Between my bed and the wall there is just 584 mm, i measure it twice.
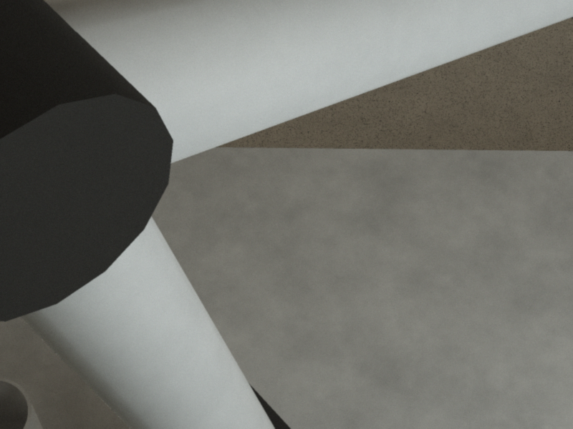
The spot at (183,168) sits 1220 mm from the camera.
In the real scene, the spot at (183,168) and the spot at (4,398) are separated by 350 mm, point to point.
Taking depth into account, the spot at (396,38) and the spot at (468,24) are 67 mm apart.
